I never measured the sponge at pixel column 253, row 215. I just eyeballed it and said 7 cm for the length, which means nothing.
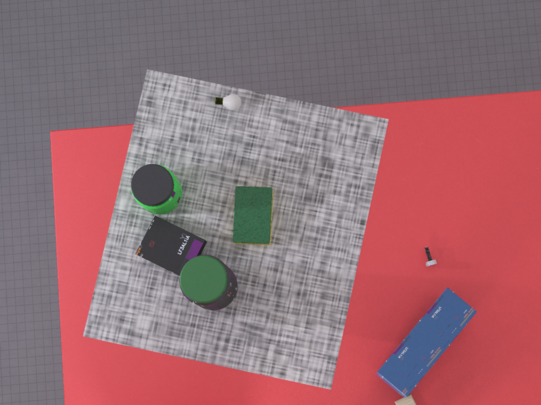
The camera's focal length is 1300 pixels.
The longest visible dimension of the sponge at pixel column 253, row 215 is 10 cm.
